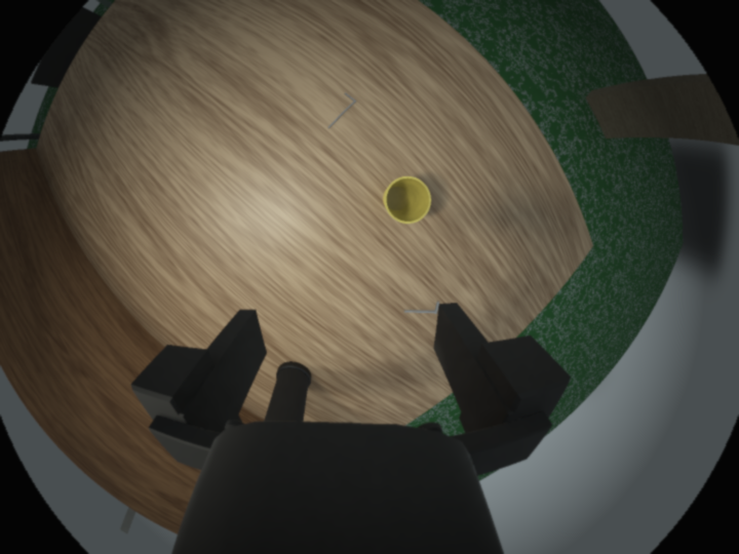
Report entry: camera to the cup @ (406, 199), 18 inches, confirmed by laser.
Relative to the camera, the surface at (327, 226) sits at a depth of 18 inches.
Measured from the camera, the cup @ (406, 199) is 18 inches away.
